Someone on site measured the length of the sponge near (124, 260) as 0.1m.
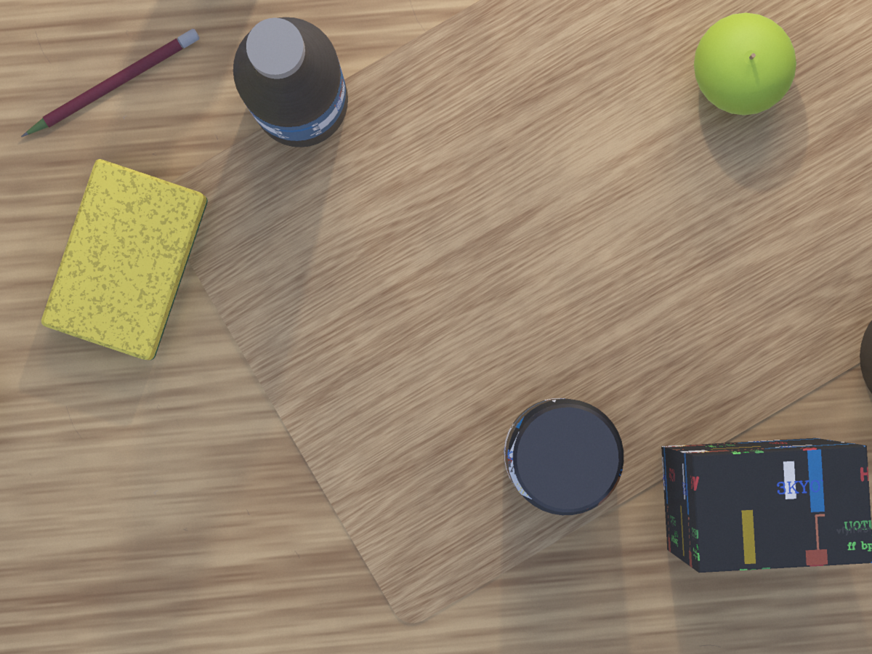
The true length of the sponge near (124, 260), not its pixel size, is 0.1m.
